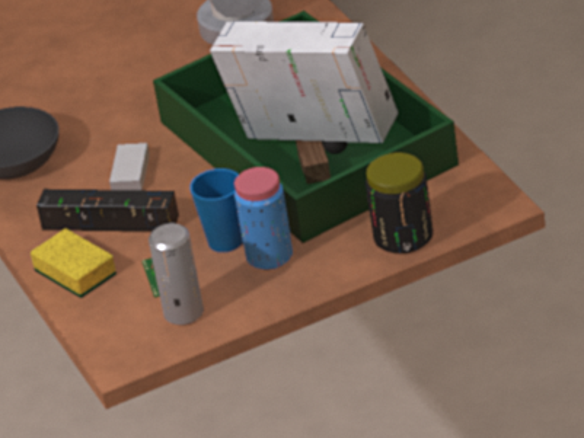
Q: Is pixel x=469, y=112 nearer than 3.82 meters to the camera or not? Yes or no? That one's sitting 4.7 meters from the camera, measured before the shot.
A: No.
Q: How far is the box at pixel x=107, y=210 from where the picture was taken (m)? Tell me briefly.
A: 3.3 meters.
